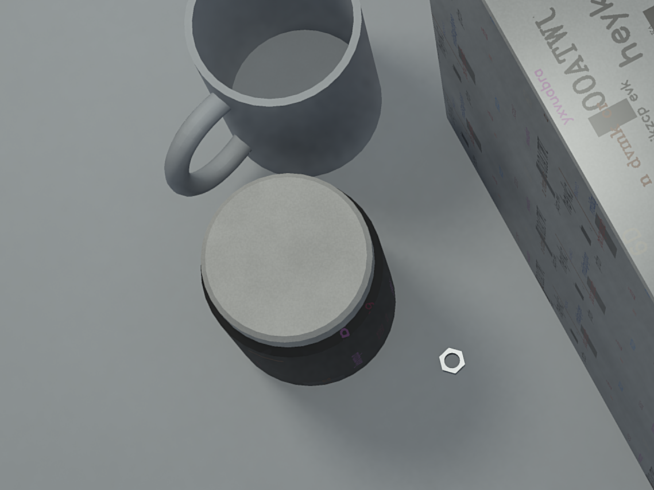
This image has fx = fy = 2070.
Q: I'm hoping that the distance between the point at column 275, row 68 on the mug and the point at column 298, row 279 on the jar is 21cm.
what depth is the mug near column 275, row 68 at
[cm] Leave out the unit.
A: 90.4
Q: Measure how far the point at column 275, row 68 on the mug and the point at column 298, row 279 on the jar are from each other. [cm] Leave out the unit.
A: 15.1
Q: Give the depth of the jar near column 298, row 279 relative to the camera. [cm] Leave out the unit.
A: 78.3
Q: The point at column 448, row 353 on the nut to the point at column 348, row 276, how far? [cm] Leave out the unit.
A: 10.3
